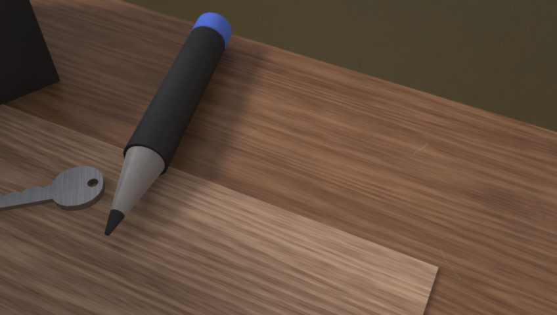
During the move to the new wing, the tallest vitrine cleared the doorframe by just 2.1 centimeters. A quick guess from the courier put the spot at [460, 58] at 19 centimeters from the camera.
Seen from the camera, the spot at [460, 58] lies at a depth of 128.8 centimeters.
